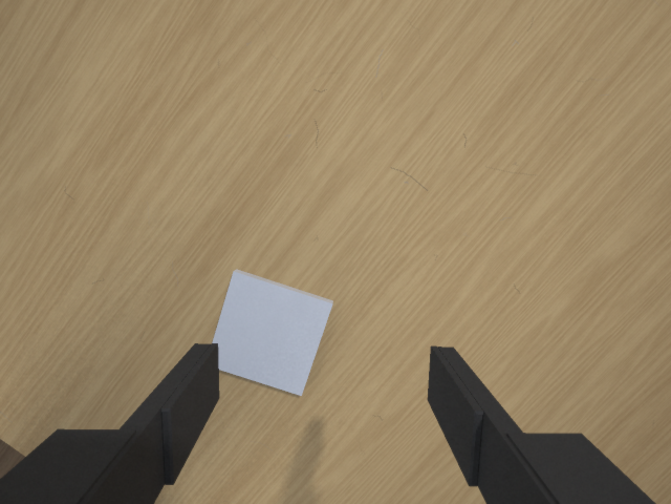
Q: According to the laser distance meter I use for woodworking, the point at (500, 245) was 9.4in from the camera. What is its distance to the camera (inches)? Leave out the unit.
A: 9.4
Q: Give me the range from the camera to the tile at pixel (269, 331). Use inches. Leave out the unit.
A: 9.6
